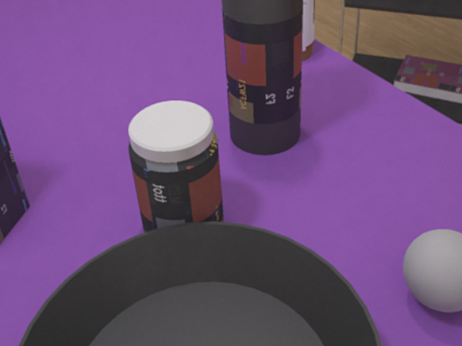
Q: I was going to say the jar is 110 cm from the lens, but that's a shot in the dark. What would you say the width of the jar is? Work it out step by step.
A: Depth: about 48.2 cm
Edge pixels: (132, 170), (218, 158)
Size in pixels = sqrt((218 - 132)^2 + (170 - 158)^2) = 87 px
Focal length: about 610 px
Physical size = depth * size in pixels / focal length = 48.2 * 87 / 610 = 6.9 cm
